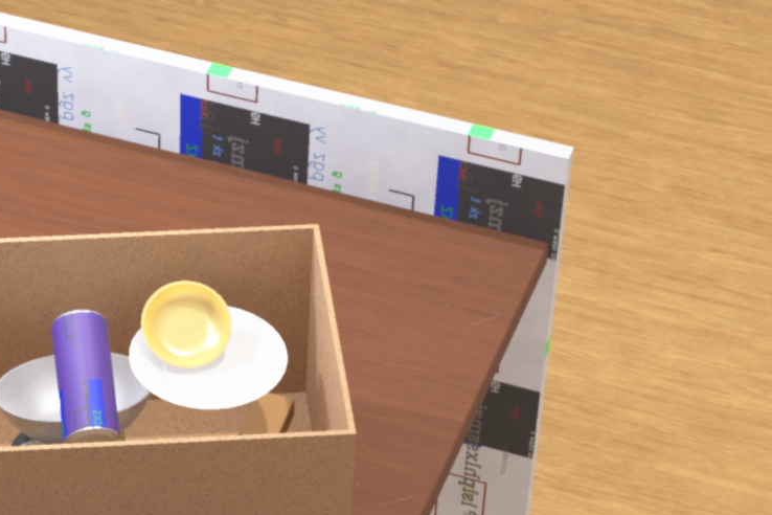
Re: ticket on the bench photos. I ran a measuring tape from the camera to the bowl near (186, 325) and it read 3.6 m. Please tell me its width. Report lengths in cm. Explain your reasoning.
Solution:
Depth = 360.0 cm (given)
Endpoints: (155, 292), (217, 355)
Size in the image = √((217 − 155)² + (355 − 292)²) = 88 px
Focal length ≈ 3070 px
Actual size = depth × size in the image ÷ focal length = 360.0 × 88 ÷ 3070 = 10.3 cm
